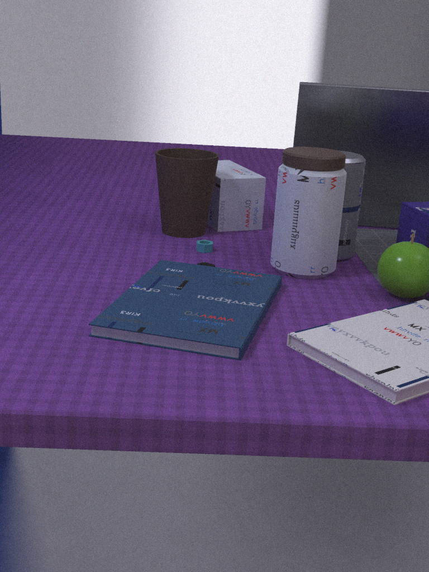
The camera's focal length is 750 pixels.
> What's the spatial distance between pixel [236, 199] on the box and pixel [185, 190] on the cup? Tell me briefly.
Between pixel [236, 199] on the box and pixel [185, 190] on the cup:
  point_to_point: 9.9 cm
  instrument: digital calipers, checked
Based on your figure, 9.9 cm.
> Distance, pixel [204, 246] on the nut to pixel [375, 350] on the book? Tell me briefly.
Straight line: 37.5 cm.
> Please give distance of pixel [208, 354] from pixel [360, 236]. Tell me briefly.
It comes to 52 cm.
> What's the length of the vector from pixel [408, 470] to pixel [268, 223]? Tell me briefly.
I get 118.6 cm.
